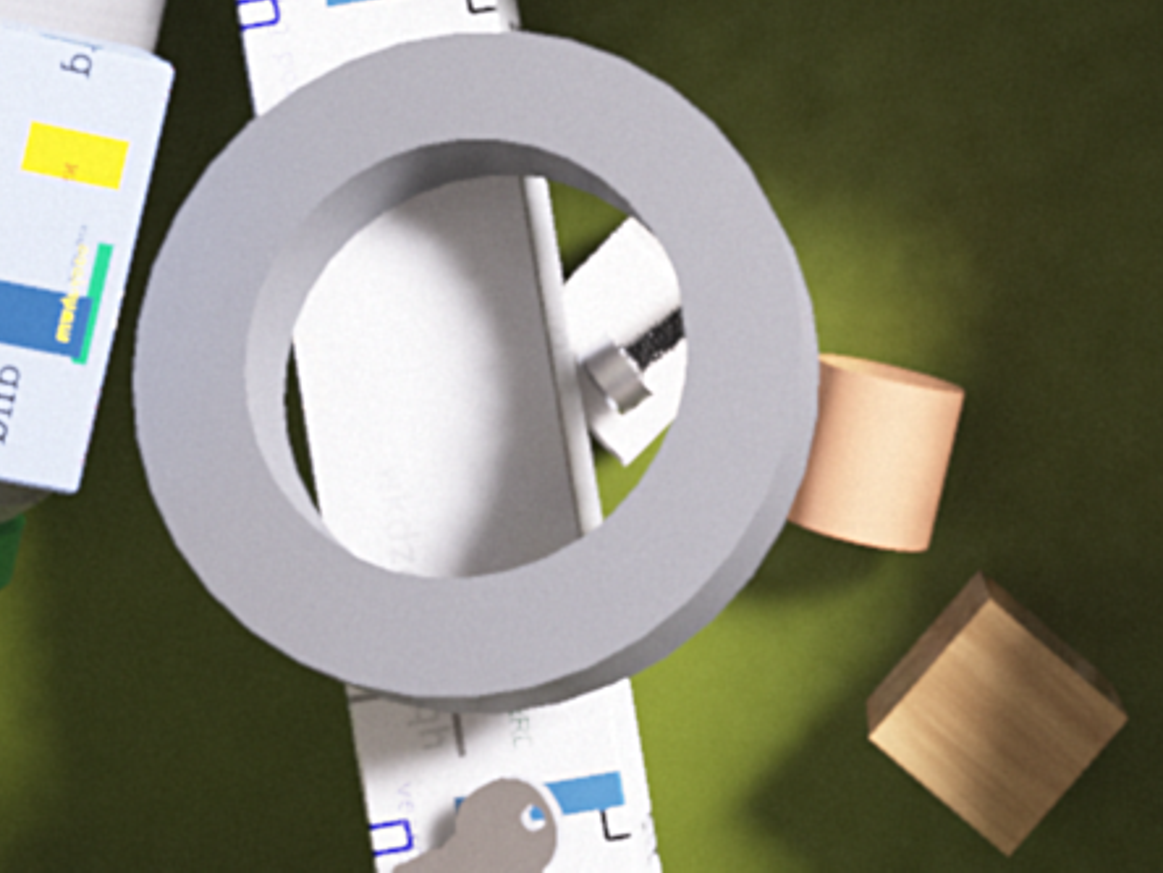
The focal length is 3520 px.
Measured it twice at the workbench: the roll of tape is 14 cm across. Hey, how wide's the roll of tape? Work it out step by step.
Physical size = 14.0 cm (given)
Answer: 14.0 cm
